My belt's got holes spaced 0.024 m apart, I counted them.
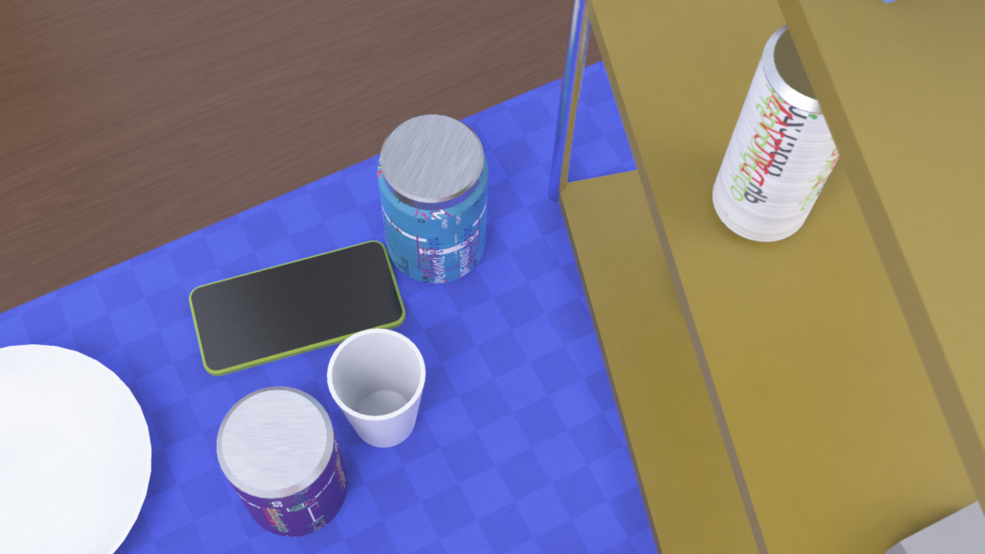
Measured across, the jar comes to 0.074 m.
